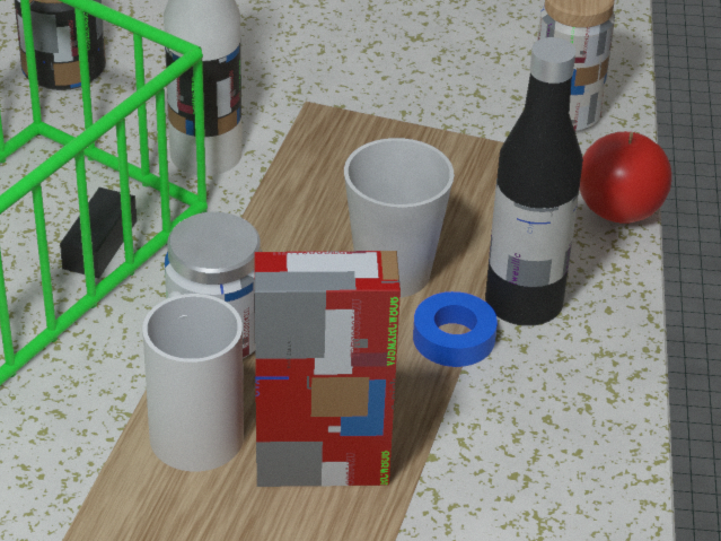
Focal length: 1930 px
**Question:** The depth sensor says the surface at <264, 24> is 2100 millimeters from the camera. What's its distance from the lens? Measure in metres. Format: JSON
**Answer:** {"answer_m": 2.1}

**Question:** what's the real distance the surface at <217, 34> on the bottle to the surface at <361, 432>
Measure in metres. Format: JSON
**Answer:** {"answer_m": 0.44}

